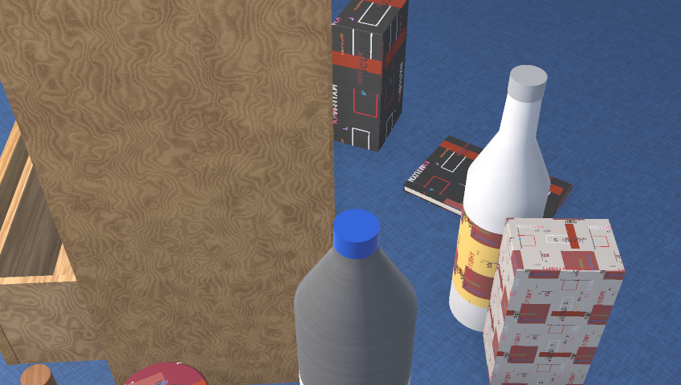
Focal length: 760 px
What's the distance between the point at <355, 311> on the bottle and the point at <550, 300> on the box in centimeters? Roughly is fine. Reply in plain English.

Around 24 cm, point to point.

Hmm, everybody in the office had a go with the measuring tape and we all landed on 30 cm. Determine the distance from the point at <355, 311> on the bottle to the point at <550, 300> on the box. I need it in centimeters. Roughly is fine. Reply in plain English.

30 cm, going by the figure you gave.

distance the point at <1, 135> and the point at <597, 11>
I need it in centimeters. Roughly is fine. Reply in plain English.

It comes to 120 cm.

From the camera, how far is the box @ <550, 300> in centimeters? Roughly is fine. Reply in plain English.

84 cm from the camera.

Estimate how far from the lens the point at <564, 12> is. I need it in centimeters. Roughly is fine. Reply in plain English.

It's 161 cm away.

